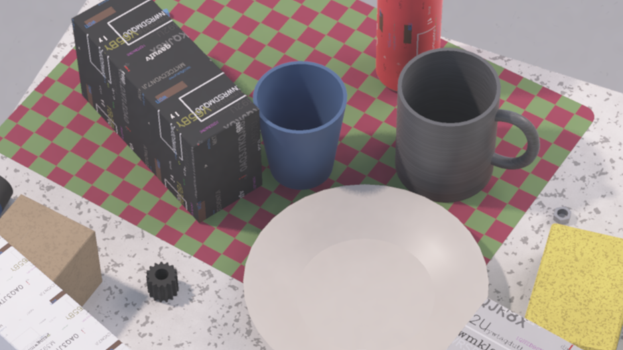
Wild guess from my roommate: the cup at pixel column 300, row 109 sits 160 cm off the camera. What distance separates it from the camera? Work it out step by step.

Real size ≈ 6.7 cm
Endpoints: (261, 134), (343, 114)
Size in the image = sqrt((343 - 261)^2 + (134 - 114)^2) = 84 px
Focal length ≈ 2250 px
Depth = focal length * real size / size in the image = 2250 * 6.7 / 84 = 179.5 cm
